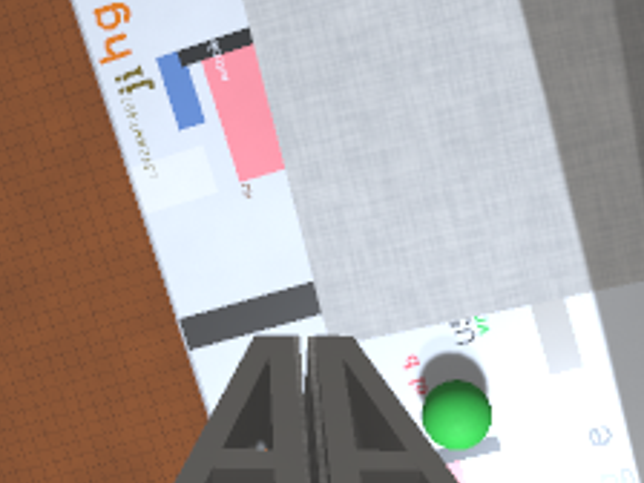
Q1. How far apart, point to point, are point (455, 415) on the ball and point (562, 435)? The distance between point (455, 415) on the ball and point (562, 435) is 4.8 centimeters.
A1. 4.8 centimeters

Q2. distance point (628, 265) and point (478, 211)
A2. around 5.6 centimeters

